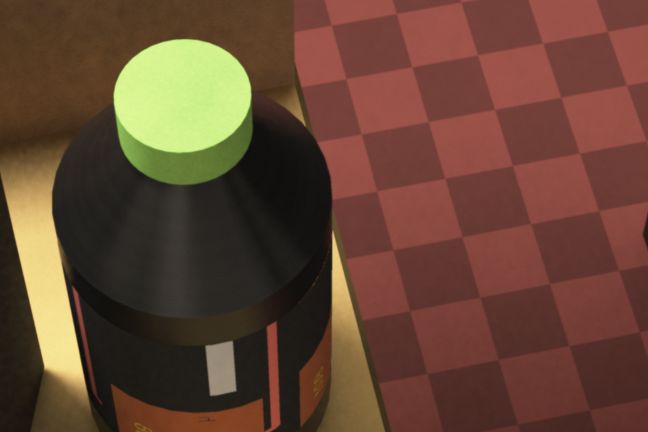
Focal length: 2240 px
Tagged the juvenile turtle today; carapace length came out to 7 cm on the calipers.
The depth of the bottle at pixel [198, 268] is 50 cm.
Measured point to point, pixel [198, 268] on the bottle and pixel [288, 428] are 9 cm apart.
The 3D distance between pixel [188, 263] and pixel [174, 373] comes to 4 cm.
